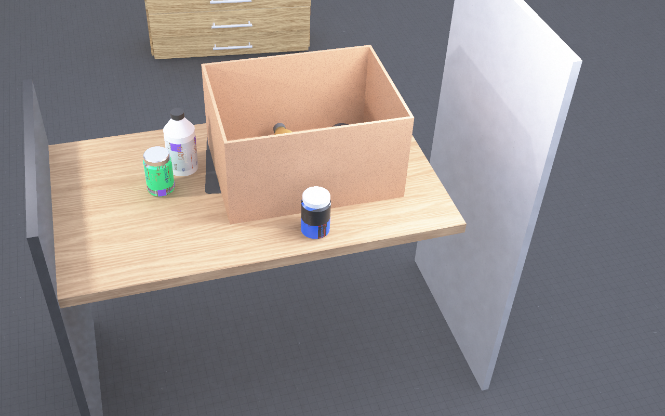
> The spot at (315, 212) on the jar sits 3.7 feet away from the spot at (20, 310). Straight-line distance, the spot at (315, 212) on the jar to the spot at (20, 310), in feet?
3.7
